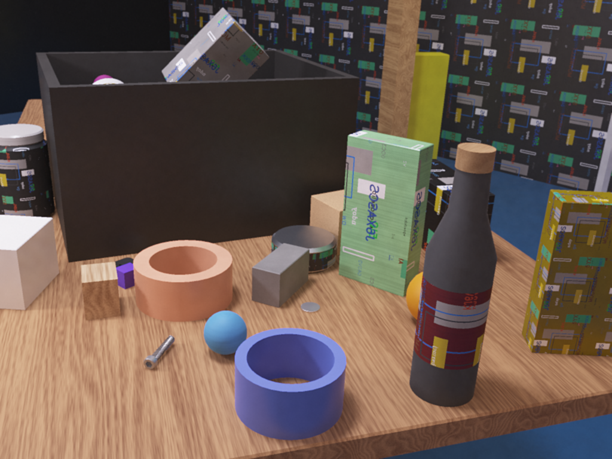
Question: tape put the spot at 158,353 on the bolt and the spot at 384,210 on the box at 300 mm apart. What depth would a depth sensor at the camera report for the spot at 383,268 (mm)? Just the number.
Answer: 761

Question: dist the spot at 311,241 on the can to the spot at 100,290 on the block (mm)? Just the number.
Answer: 269

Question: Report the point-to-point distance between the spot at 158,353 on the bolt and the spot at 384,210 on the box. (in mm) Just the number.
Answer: 300

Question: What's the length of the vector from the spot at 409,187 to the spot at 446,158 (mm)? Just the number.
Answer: 2948

